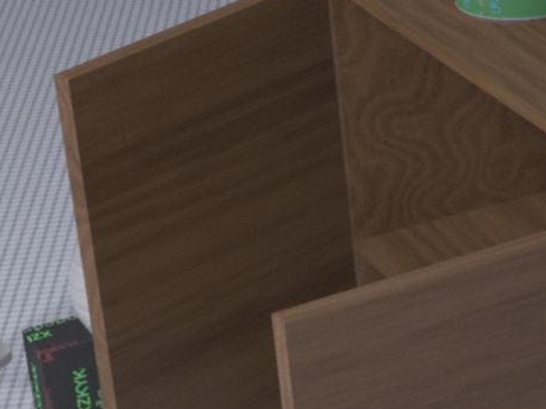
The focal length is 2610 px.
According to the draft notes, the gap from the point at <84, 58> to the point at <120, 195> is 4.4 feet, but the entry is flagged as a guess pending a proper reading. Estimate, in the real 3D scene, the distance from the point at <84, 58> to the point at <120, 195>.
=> 3.8 feet
